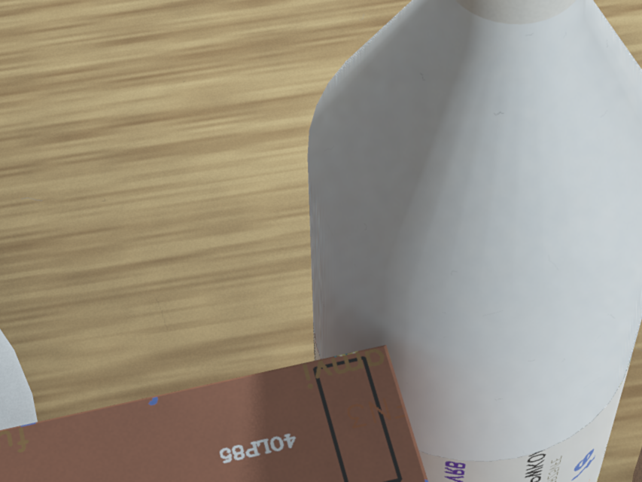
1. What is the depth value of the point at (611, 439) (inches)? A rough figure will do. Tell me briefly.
Approximately 25 in.
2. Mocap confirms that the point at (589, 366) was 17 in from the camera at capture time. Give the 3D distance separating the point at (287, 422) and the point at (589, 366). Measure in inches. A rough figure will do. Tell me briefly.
Straight line: 3 in.
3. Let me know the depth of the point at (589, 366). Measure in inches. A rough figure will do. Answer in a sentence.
That's given as 17 in.
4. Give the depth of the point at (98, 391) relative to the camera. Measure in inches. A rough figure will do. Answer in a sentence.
That's 26 in.
